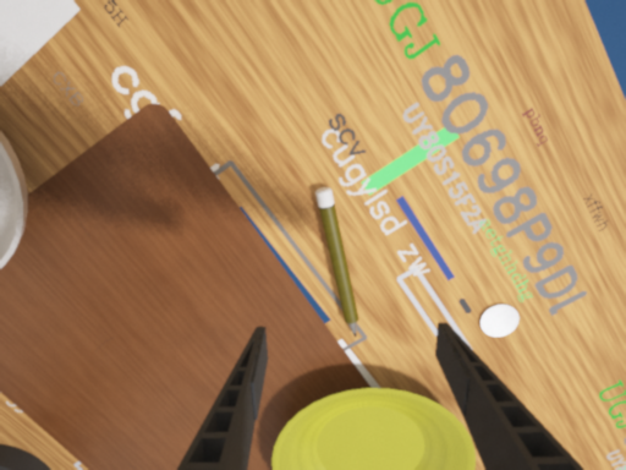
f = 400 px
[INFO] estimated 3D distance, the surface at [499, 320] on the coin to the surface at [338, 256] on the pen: 12.1 cm
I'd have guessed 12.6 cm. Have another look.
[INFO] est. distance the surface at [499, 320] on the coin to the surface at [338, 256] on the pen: 12.1 cm
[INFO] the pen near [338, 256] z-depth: 24.9 cm
